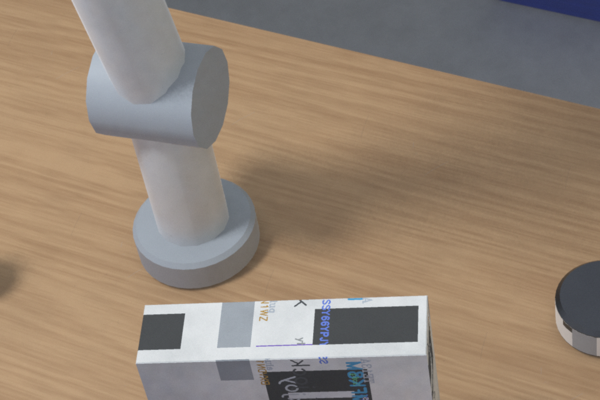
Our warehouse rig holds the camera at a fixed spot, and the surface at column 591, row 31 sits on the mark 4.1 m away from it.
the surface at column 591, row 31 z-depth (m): 4.1
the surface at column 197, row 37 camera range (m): 2.44
